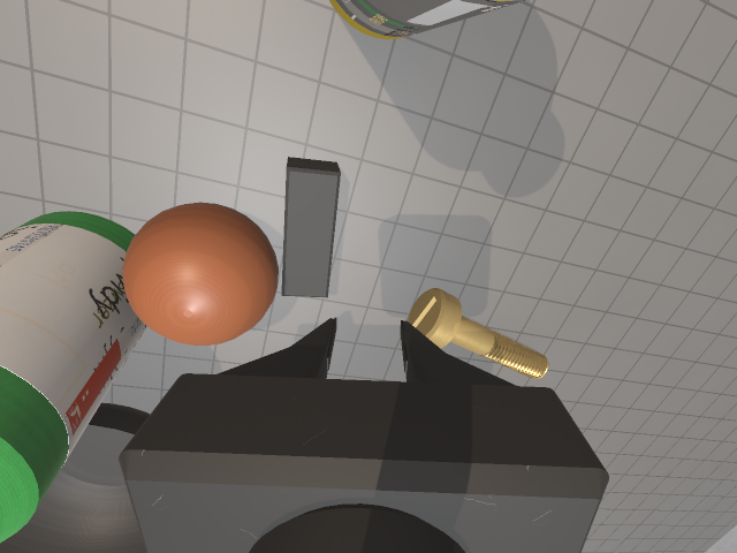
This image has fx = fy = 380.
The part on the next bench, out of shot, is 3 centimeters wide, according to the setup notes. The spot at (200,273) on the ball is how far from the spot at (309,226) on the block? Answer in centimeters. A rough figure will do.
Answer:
5 centimeters.
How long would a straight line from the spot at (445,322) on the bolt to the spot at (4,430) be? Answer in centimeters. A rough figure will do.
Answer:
15 centimeters.
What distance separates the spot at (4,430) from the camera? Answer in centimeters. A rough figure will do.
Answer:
9 centimeters.
